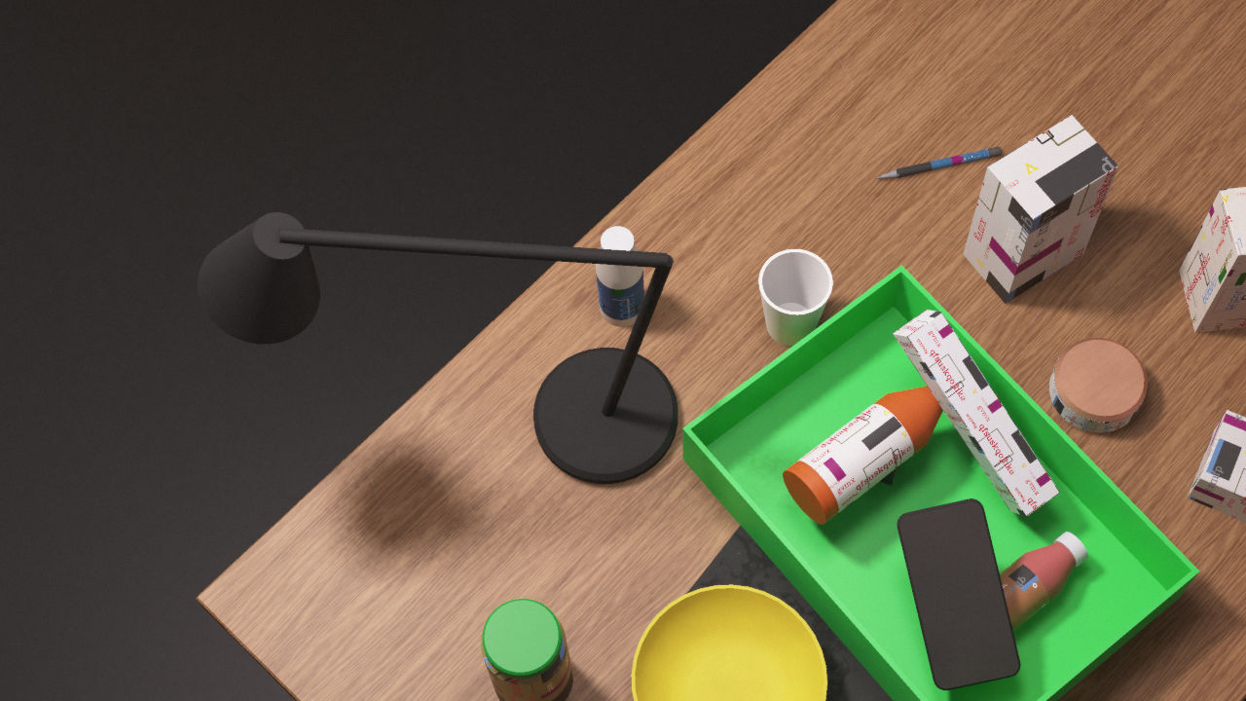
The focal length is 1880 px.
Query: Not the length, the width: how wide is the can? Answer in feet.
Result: 0.3 feet.
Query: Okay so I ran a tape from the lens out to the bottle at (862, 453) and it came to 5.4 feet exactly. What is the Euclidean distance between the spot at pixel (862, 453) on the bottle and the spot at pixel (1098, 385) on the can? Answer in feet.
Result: 0.8 feet.
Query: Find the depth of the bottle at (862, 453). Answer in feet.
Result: 5.4 feet.
